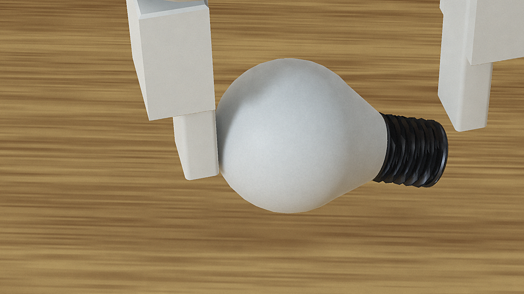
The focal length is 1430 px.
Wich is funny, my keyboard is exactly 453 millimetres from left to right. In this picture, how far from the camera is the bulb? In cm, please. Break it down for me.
Physical size ≈ 4.5 cm
Endpoints: (326, 68), (336, 197)
Apparent size = √((336 - 326)² + (197 - 68)²) = 129 px
Depth = focal length × physical size / apparent size = 1430 × 4.5 / 129 = 49.9 cm
